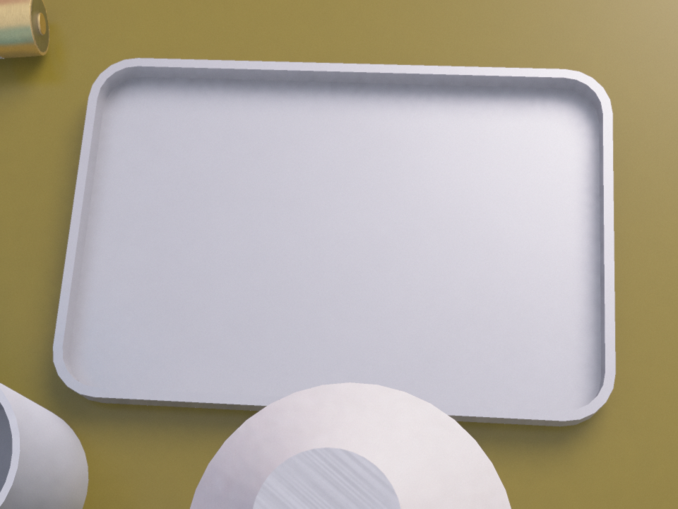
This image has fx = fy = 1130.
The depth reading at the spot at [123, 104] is 597 mm.
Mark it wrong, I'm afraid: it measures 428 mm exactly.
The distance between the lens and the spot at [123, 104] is 428 mm.
